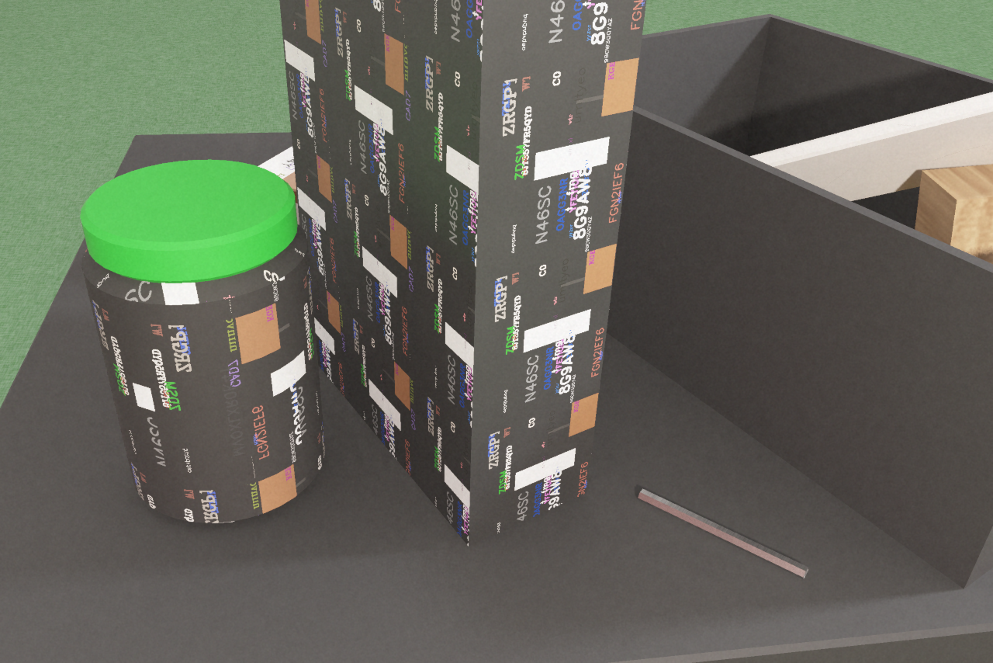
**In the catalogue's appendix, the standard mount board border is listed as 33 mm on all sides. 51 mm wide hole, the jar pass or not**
Nope.

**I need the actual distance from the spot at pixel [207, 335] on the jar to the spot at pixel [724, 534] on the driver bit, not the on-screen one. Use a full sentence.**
The vector from the spot at pixel [207, 335] on the jar to the spot at pixel [724, 534] on the driver bit has a length of 206 mm.

